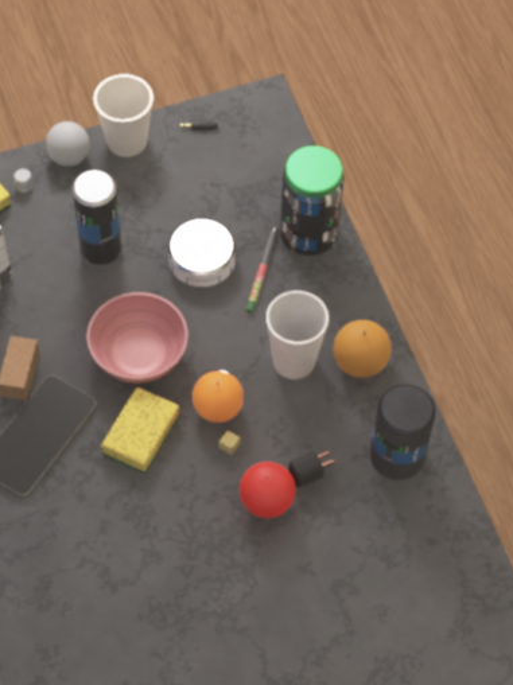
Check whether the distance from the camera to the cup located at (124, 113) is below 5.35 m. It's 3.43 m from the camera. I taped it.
yep

